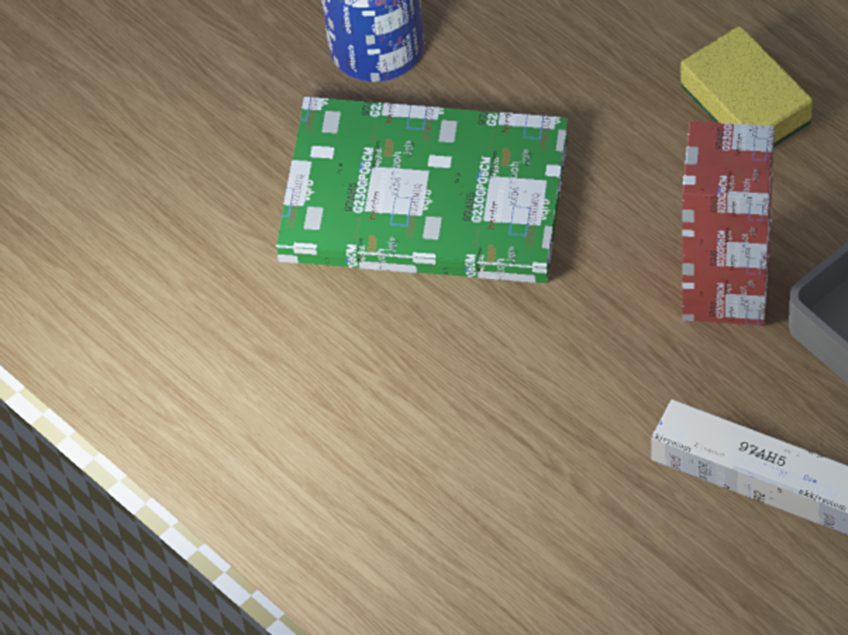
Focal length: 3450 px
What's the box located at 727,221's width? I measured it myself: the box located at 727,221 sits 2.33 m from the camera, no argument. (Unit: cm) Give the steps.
Distance = 233.0 cm, as given
Endpoints: (682, 221), (770, 224)
Size in pixels = √((770 − 682)² + (224 − 221)²) = 88 px
Physical size = distance × size in pixels / focal length = 233.0 × 88 / 3450 = 5.9 cm
